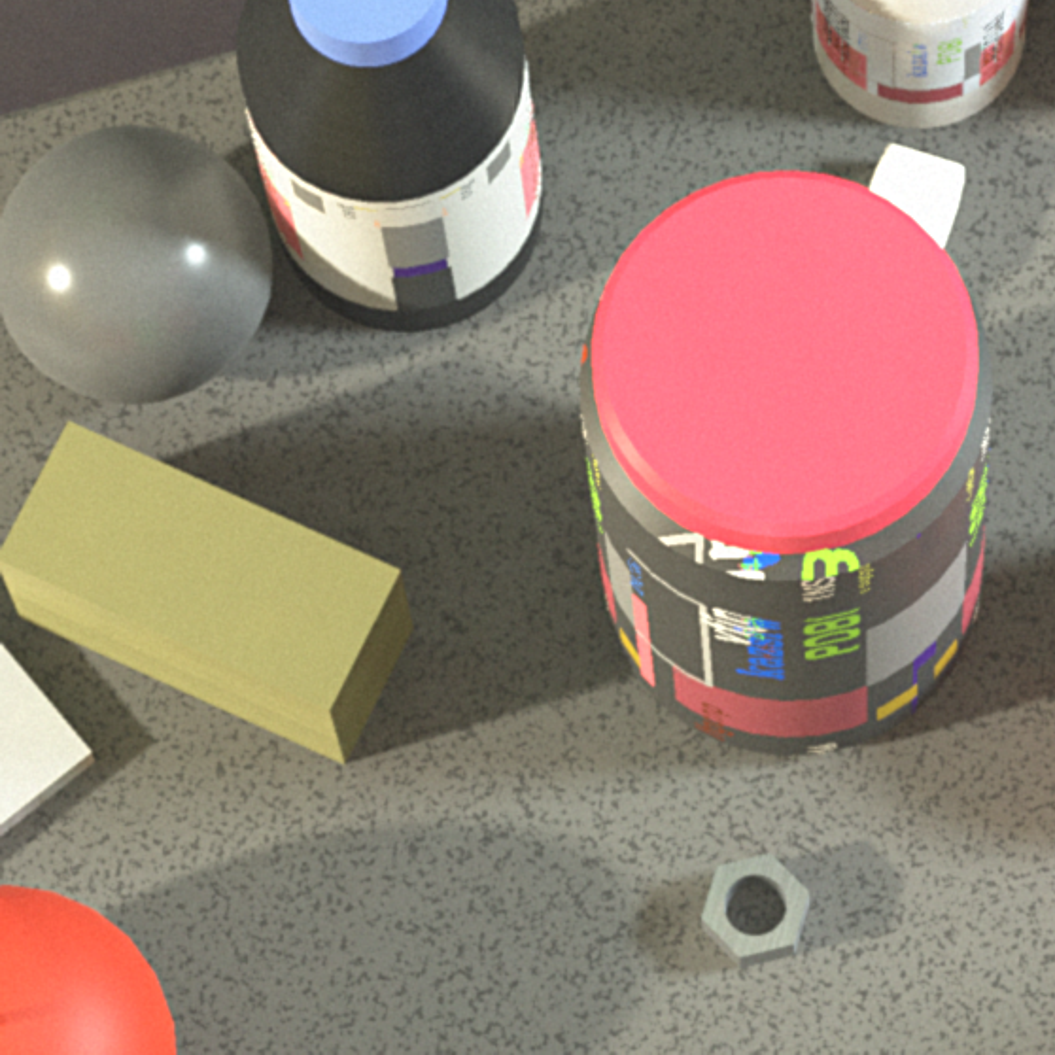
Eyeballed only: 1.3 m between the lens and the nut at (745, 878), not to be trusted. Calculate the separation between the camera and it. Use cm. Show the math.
Physical size: about 2.2 cm
Edges: (701, 924), (807, 897)
Size in pixels = sqrt((807 - 701)^2 + (924 - 897)^2) = 109 px
Focal length: about 6850 px
Depth = focal length * physical size / size in pixels = 6850 * 2.2 / 109 = 138.3 cm
